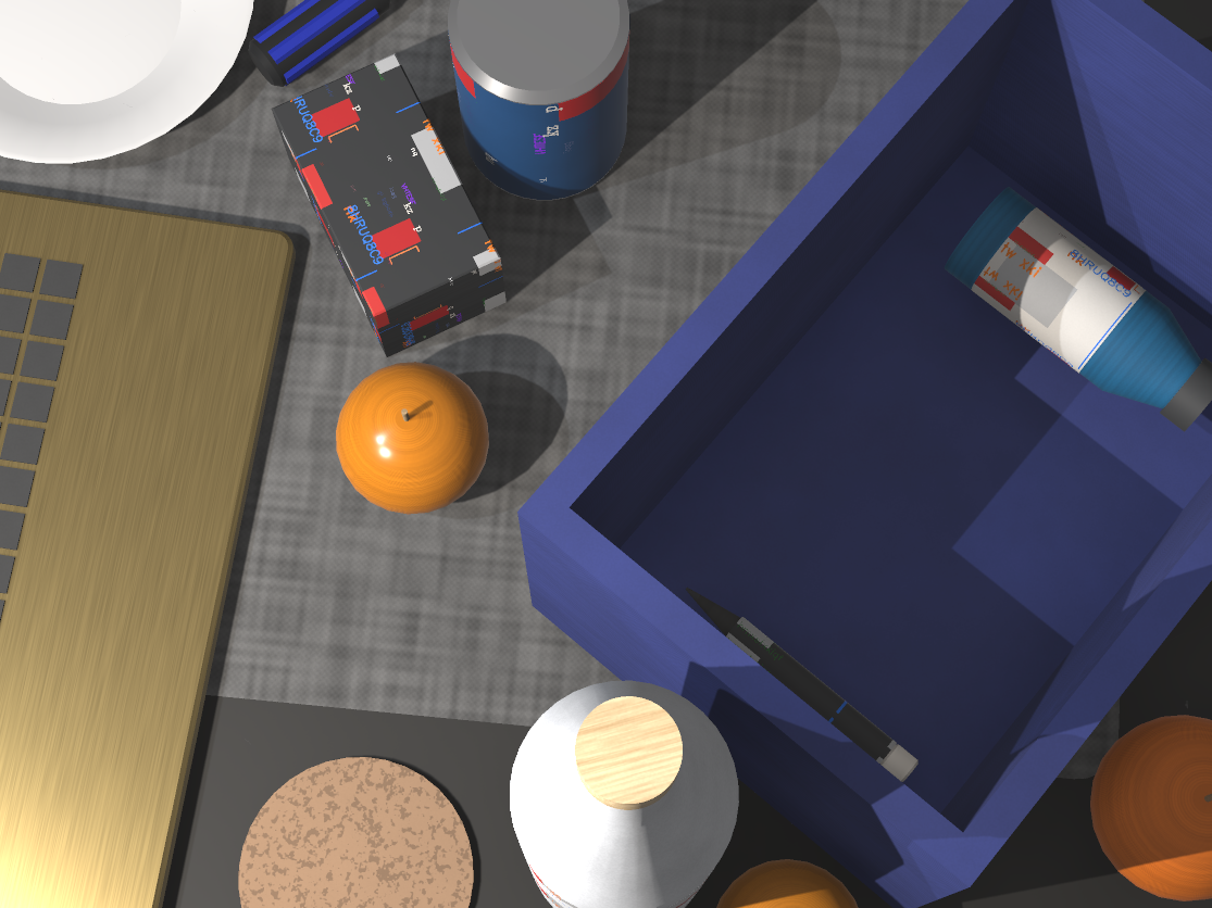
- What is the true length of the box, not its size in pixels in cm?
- 11.6cm
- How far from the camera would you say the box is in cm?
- 89.3cm
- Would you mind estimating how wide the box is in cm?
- 6cm
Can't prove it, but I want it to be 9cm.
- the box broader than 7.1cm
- no
